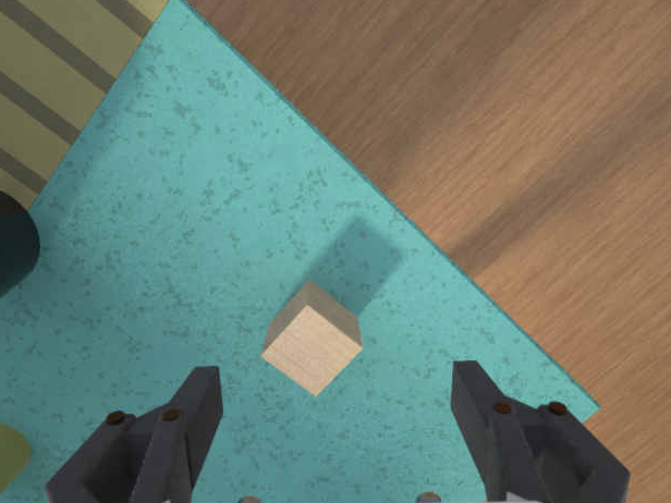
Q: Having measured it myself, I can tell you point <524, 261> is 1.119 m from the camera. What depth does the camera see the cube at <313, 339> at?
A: around 0.228 m
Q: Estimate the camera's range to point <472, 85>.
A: around 0.996 m
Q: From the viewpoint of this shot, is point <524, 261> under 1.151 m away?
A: yes
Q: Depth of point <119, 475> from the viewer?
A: around 0.107 m
